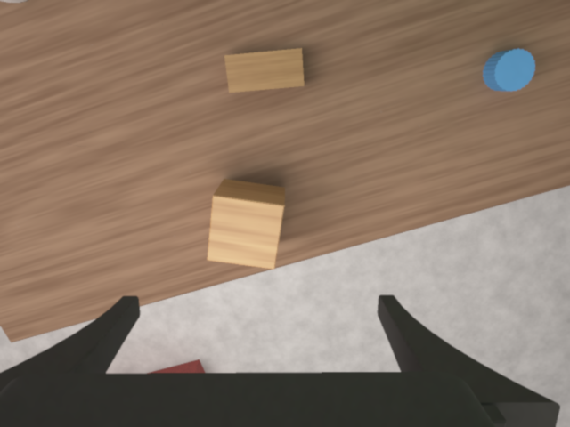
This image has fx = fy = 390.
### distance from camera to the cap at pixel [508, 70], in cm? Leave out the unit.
27.2

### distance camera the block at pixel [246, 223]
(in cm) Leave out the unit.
27.5

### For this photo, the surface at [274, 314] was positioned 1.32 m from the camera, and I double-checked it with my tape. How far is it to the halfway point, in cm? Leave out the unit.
66

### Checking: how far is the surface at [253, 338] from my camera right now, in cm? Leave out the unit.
135.1

